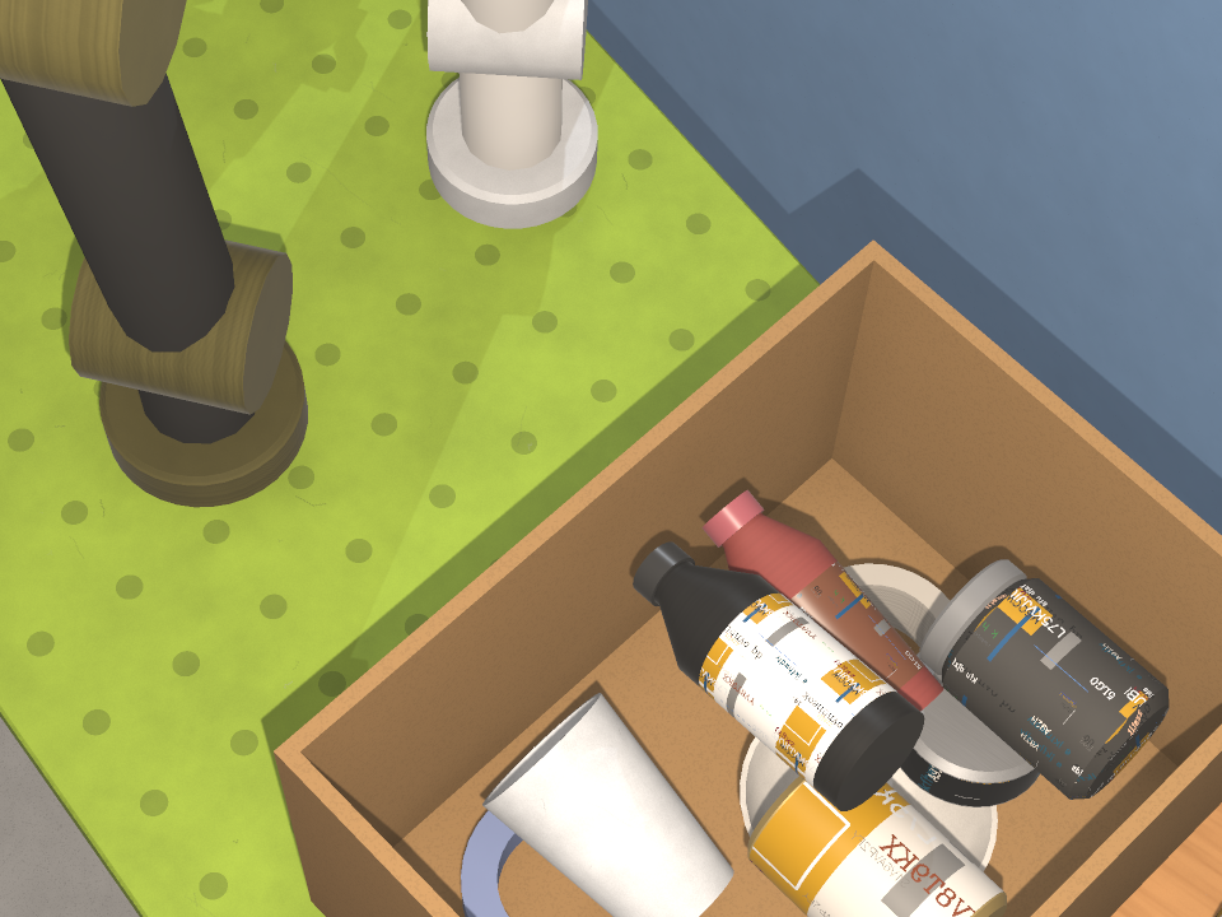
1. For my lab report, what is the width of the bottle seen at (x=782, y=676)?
around 0.06 m
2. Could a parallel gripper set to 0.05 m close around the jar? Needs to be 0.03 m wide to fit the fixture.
no
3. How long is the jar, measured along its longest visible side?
around 0.12 m
